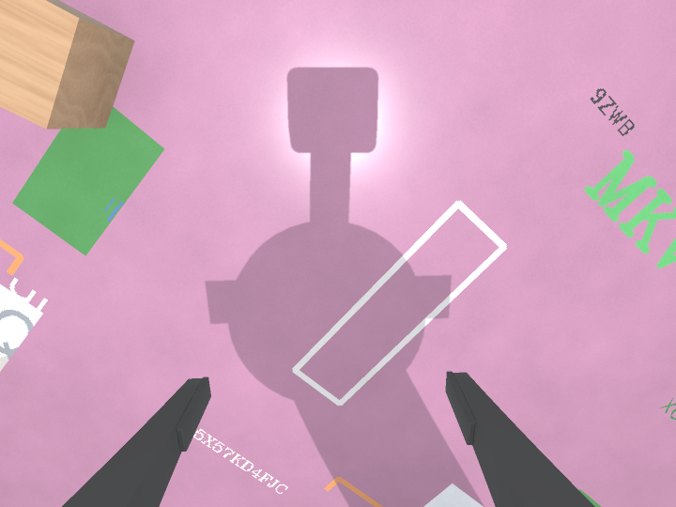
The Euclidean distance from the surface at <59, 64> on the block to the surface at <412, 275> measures 16.7 centimetres.
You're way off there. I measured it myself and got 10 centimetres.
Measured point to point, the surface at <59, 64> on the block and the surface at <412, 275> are 10 centimetres apart.
